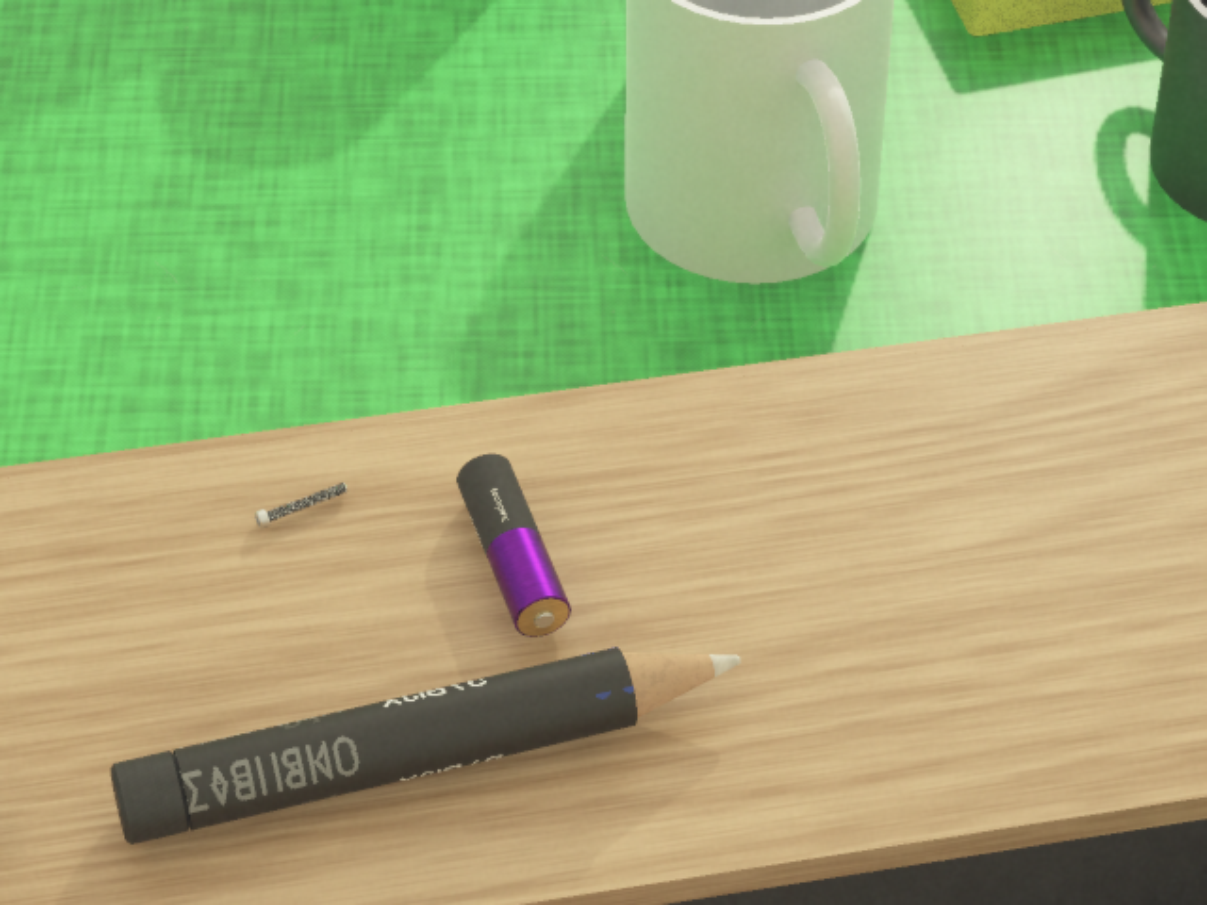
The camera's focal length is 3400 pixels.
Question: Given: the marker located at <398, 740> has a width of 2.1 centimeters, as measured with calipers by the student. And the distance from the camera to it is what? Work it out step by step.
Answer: Physical size = 2.1 cm (your figure)
Edge pixels: (419, 692), (437, 771)
Apparent size = sqrt((437 - 419)^2 + (771 - 692)^2) = 81 px
Distance = focal length * physical size / apparent size = 3400 * 2.1 / 81 = 88.1 cm
